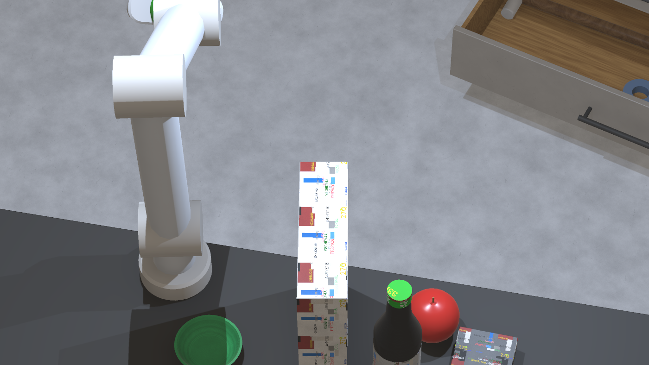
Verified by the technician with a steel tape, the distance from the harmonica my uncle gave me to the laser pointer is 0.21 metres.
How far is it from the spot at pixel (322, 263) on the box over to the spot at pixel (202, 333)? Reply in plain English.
Estimated: 0.32 metres.
